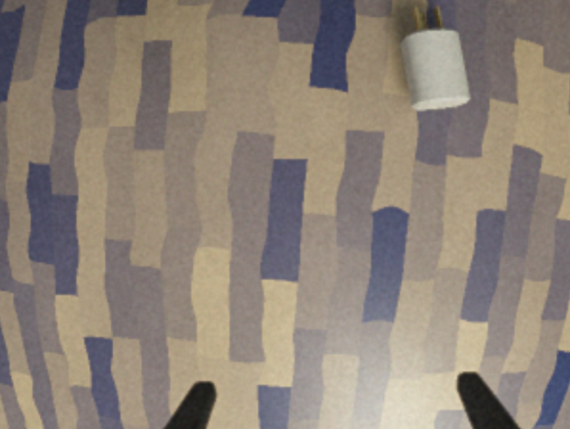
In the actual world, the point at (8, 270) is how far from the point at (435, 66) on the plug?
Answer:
31.7 centimetres.
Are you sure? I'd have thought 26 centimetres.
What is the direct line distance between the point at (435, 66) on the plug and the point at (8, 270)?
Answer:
31.7 centimetres.
